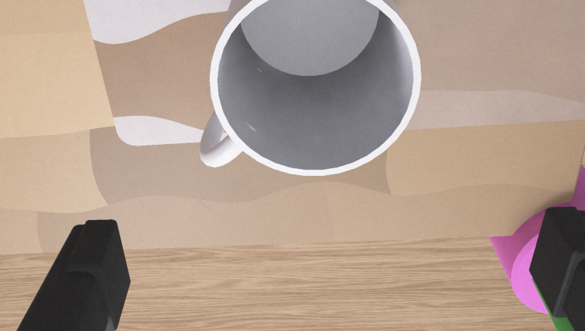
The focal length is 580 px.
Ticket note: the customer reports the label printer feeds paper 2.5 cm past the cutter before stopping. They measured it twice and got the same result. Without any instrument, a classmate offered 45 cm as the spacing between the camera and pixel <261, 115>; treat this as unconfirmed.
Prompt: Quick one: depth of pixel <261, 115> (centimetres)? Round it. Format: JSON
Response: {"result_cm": 28}

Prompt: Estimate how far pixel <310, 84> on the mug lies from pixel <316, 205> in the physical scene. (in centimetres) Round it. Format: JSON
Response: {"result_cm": 10}

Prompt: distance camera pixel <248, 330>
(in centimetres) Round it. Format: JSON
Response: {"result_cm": 141}

